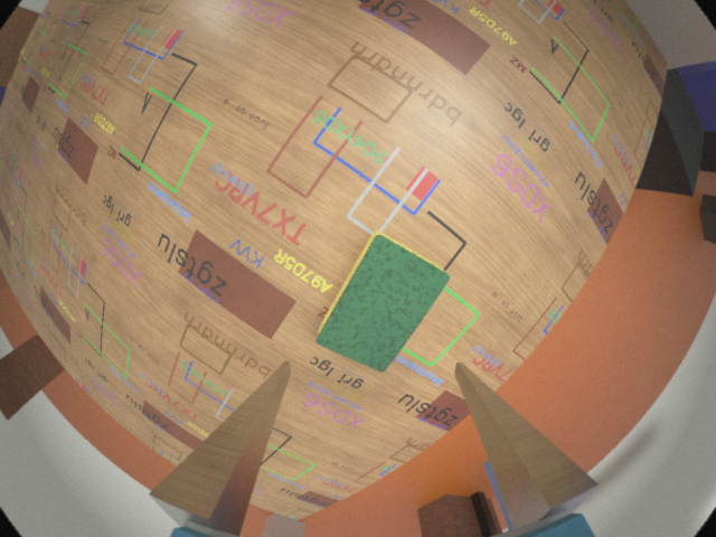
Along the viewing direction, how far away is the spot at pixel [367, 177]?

20.3 centimetres.

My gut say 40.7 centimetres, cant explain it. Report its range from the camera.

20.3 centimetres.

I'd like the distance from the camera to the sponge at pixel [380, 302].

20.2 centimetres.

